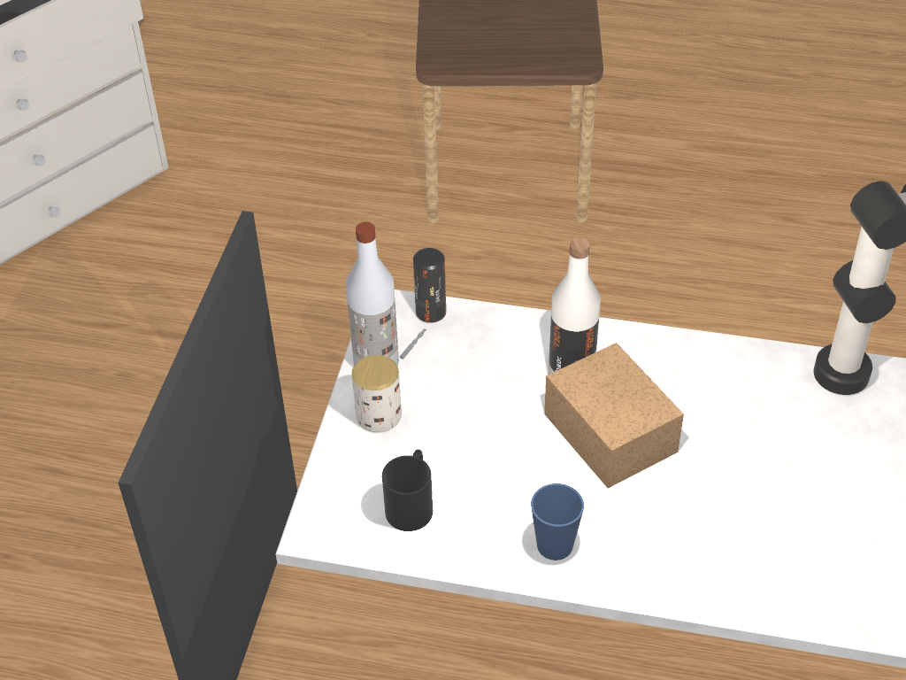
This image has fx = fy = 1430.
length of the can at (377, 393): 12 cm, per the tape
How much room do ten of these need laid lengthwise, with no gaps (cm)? That comes to 120 cm.
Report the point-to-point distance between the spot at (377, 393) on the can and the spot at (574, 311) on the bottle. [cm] Between the spot at (377, 393) on the can and the spot at (574, 311) on the bottle, the distance is 32 cm.
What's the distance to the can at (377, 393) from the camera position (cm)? The can at (377, 393) is at a depth of 215 cm.
